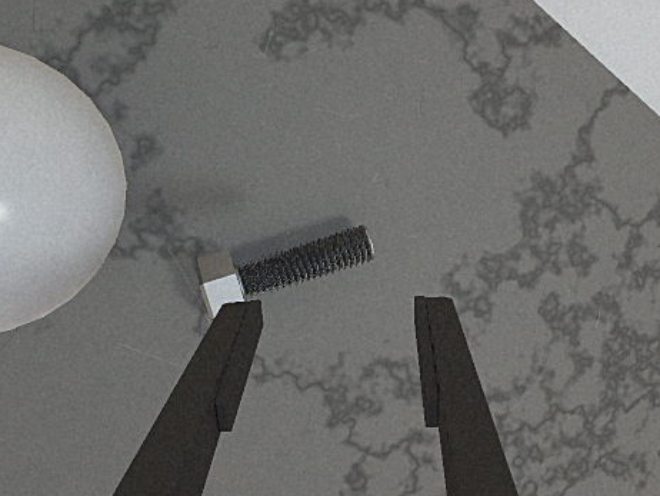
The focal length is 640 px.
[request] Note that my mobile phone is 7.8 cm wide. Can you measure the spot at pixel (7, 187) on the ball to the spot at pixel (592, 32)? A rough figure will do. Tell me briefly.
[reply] Estimated: 18 cm.
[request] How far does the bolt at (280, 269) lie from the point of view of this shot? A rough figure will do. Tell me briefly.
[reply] 19 cm.
